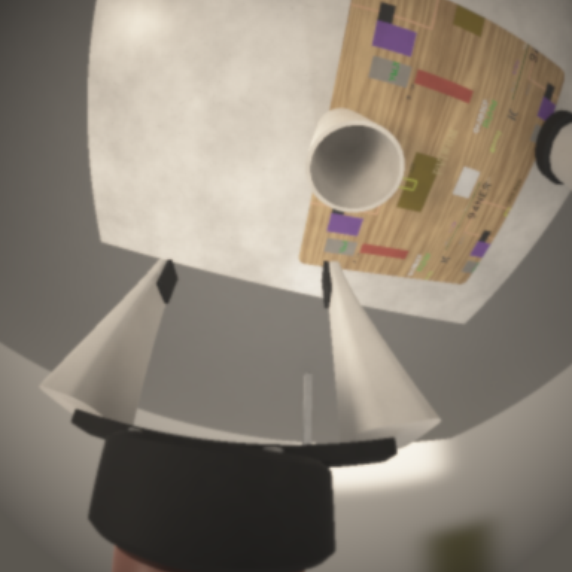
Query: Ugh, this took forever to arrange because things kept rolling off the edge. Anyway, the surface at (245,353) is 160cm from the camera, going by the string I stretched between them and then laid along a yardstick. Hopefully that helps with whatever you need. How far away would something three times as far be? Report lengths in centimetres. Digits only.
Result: 480
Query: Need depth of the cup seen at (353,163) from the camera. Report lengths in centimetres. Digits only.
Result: 17.5
